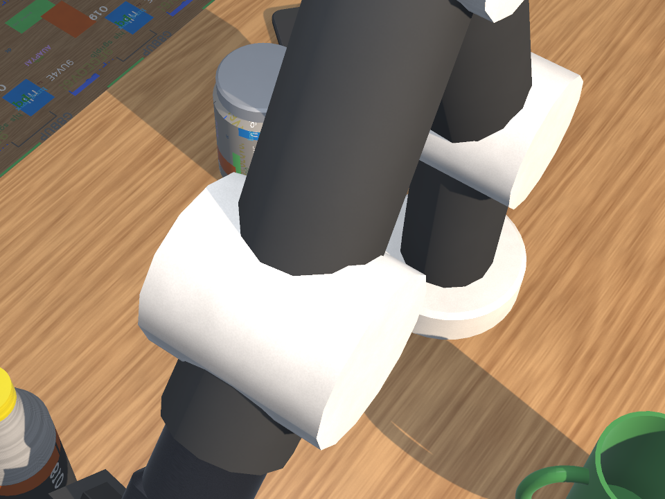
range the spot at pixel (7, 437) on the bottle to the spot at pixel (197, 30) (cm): 48
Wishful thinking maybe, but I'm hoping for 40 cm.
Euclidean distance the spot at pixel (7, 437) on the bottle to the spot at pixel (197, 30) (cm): 48
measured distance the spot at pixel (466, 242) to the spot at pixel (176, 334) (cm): 30
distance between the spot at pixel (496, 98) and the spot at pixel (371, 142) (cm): 16
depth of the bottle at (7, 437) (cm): 58
